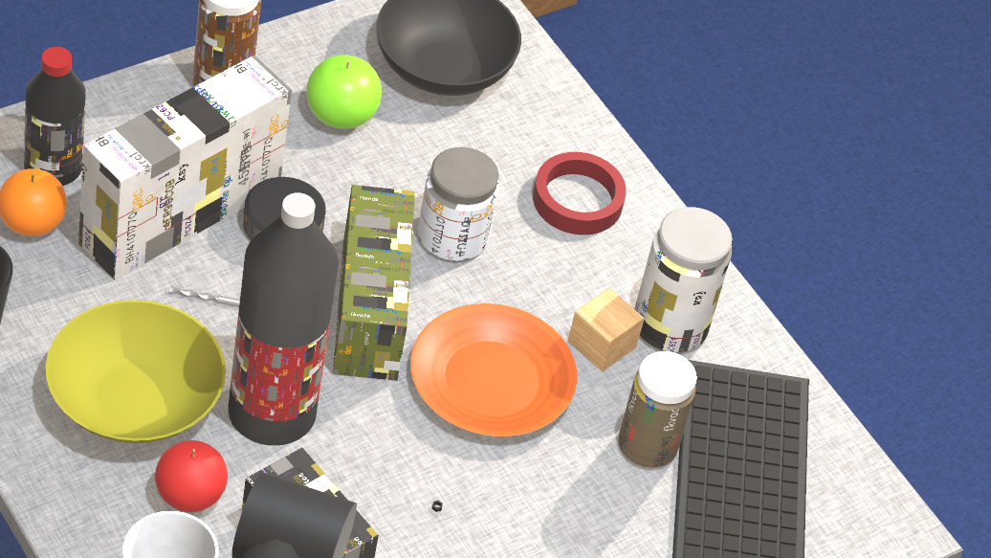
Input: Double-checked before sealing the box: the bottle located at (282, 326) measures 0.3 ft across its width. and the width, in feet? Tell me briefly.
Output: Based on your figure, 0.3 ft.
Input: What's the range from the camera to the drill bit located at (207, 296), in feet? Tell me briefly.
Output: The camera is 10.2 ft from the drill bit located at (207, 296).
